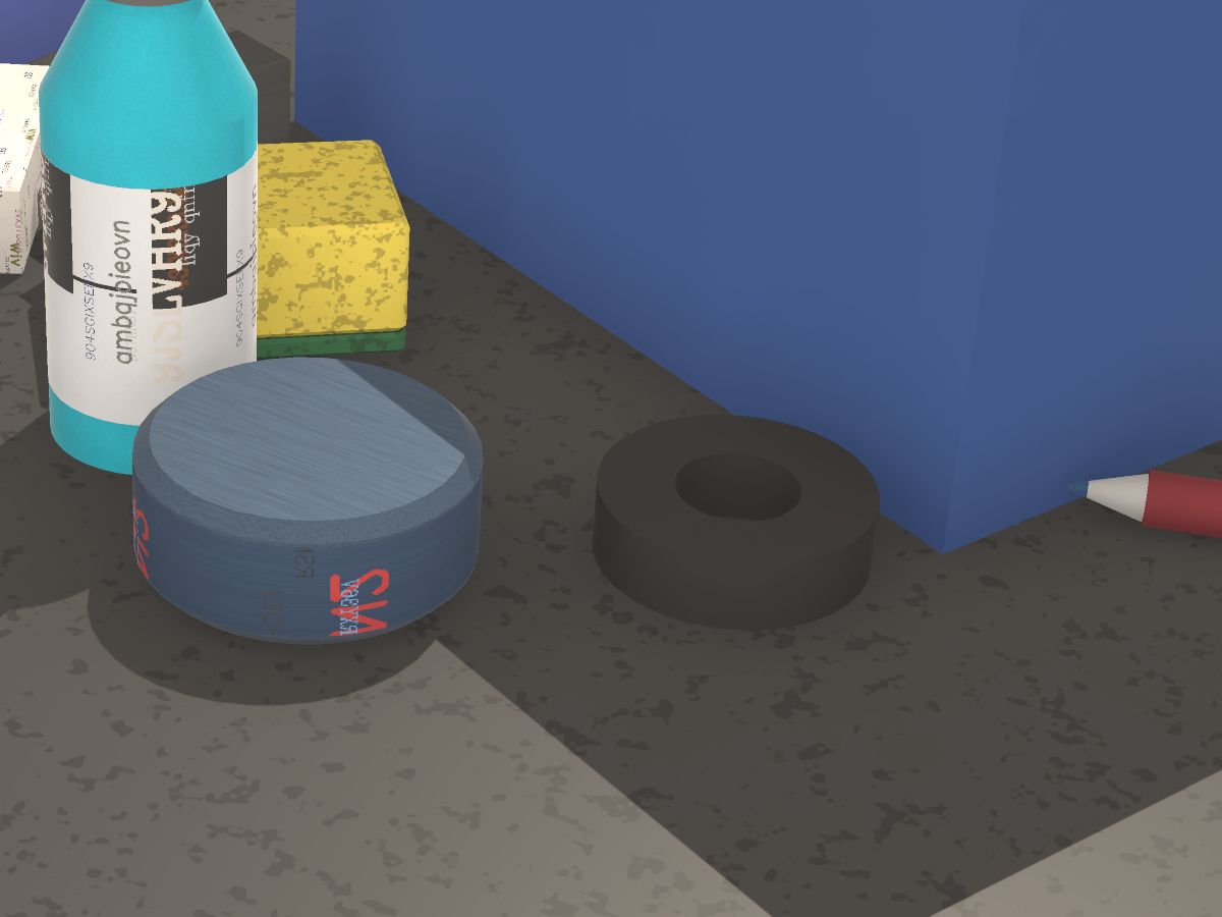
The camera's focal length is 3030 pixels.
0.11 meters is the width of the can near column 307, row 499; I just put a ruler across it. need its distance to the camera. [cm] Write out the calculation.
Actual span: about 11.0 cm (as stated)
Opposite edges: (132, 500), (481, 500)
Span in the image = 481 - 132 = 349 px
Distance = focal length * actual span / span in the image = 3030 * 11.0 / 349 = 95.5 cm
